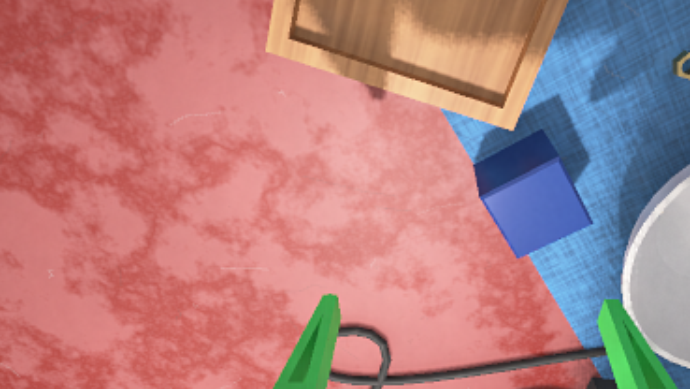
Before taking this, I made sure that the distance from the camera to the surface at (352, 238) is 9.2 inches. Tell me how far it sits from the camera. 9.2 inches
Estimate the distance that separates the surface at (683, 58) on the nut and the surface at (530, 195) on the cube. 3.2 inches
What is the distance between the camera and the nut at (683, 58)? 6.4 inches
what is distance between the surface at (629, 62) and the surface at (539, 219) 2.9 inches
